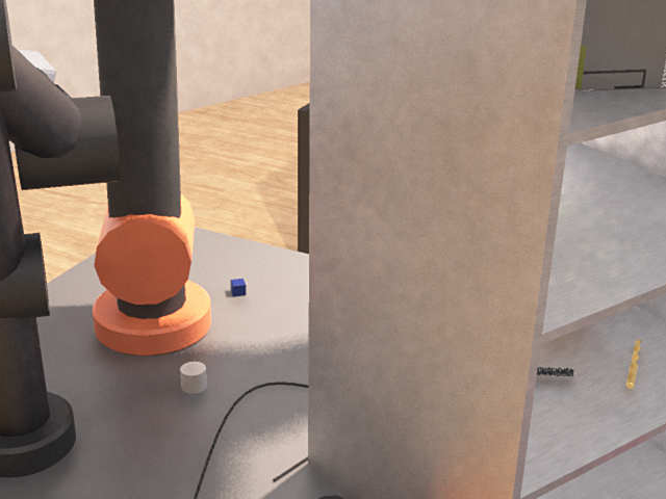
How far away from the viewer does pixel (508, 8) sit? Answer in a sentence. I'd estimate 576 millimetres.
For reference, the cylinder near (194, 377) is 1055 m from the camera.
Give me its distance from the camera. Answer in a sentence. That 1055 m doesn't fit this picture. I'd estimate 1055 millimetres.
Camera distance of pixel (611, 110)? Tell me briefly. Around 610 millimetres.
